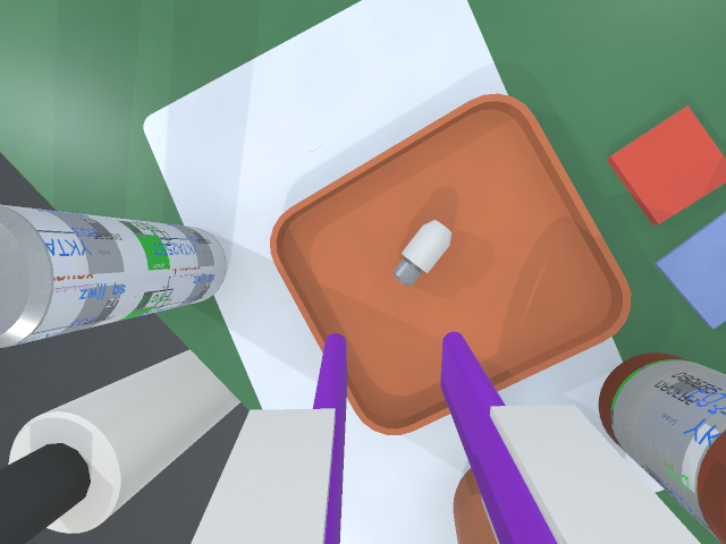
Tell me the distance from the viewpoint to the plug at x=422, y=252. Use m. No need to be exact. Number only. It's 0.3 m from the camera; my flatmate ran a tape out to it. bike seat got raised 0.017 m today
0.3

